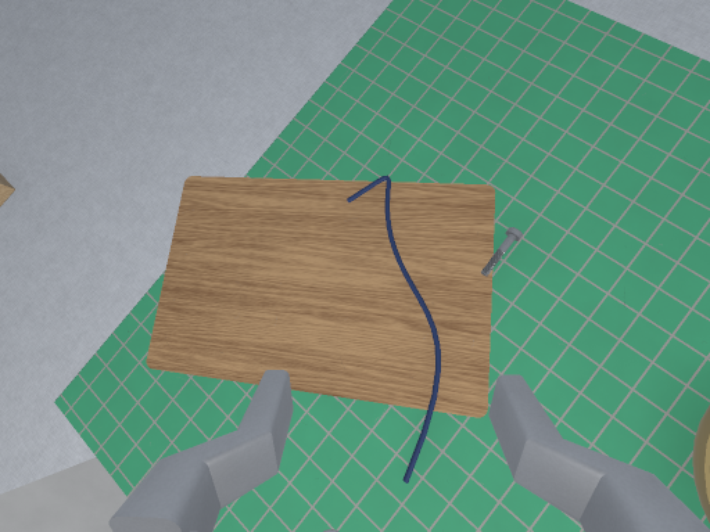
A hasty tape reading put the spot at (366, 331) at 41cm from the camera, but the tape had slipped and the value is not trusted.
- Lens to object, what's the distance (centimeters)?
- It's 35.4 cm away.
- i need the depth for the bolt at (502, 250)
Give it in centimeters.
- 33.6 cm.
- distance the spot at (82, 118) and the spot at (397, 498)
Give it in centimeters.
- ~172.3 cm
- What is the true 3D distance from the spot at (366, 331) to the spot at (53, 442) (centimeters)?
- Close to 132.8 cm.
